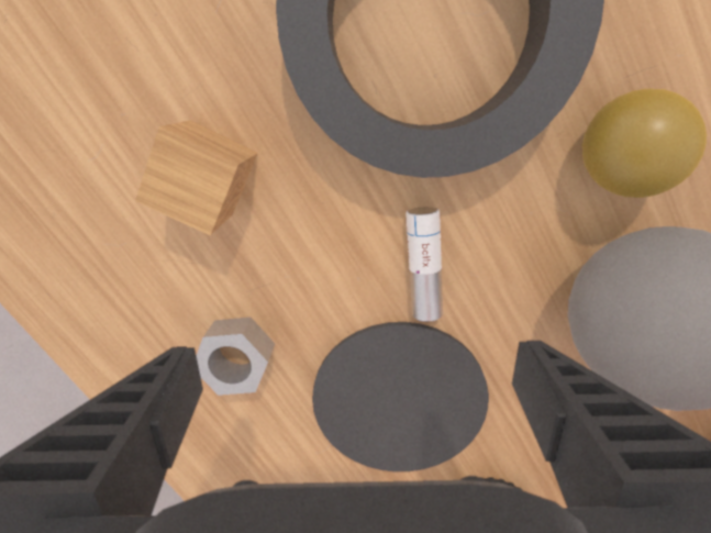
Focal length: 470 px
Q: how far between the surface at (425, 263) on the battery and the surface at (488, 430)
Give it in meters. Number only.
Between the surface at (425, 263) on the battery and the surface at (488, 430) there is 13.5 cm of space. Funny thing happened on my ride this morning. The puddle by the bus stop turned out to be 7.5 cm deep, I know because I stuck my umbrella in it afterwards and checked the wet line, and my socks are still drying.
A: 0.135
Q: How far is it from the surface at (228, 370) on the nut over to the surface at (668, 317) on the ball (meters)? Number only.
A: 0.234
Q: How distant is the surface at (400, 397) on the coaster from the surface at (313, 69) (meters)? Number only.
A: 0.199
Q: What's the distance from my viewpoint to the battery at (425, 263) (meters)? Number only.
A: 0.252
